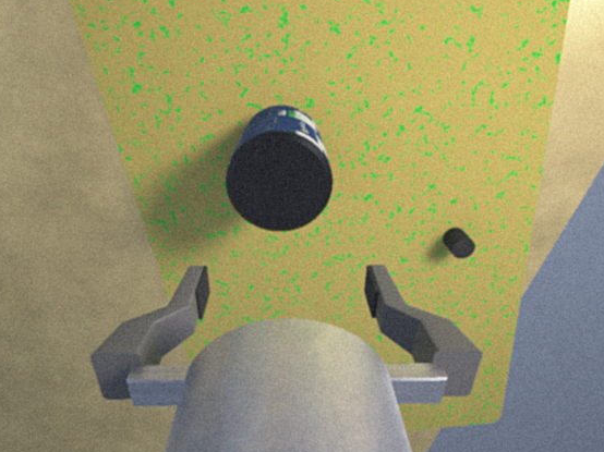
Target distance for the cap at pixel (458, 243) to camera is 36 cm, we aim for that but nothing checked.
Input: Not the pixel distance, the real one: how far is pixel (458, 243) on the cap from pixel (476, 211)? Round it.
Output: About 4 cm.
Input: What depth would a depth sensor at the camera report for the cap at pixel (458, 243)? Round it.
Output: About 38 cm.
